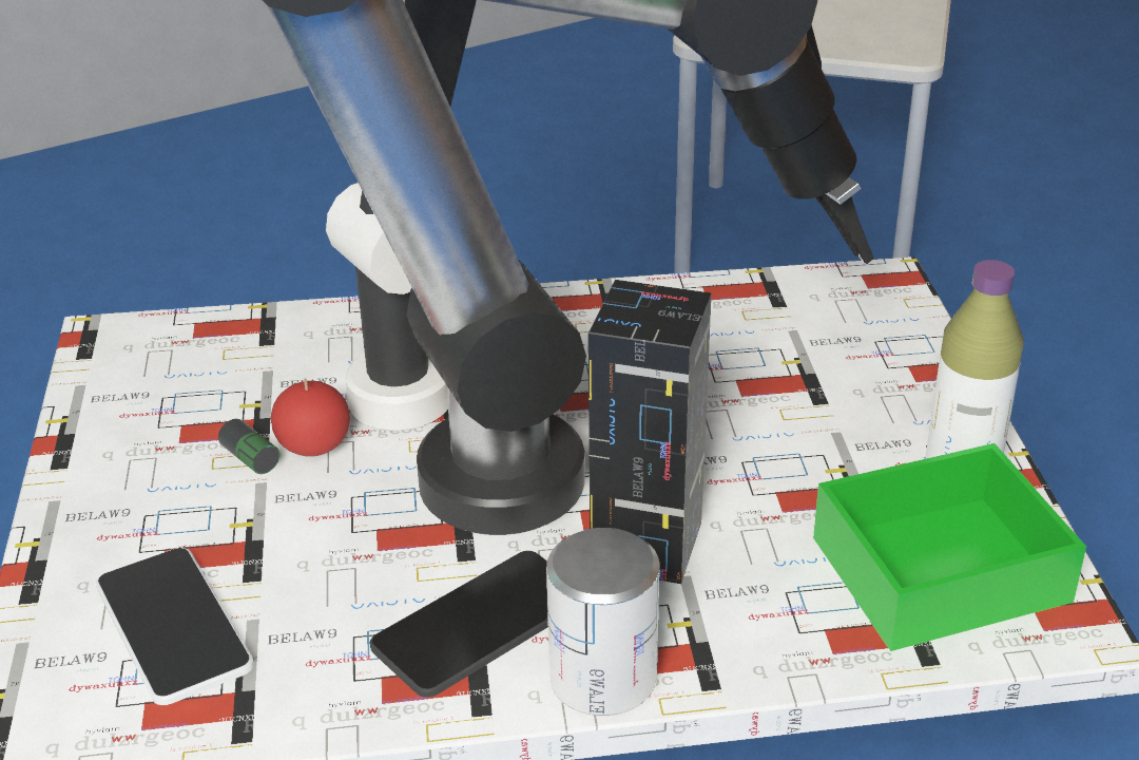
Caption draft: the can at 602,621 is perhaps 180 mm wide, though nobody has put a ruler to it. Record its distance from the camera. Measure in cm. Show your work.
True size ~ 7.1 cm
Endpoints: (548, 621), (657, 621)
Size in the image = 657 - 548 = 109 px
Focal length ~ 1590 px
Depth = focal length * true size / size in the image = 1590 * 7.1 / 109 = 103.6 cm
